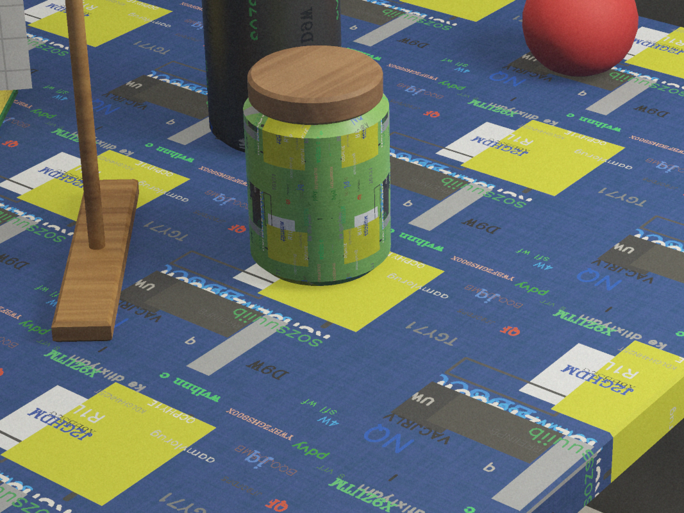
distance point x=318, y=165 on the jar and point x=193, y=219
13.3 centimetres

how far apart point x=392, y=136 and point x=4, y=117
24.3 centimetres

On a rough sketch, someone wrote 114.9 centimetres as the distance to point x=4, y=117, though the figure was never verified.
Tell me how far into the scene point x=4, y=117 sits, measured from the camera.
123 centimetres

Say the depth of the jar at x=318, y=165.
100.3 centimetres

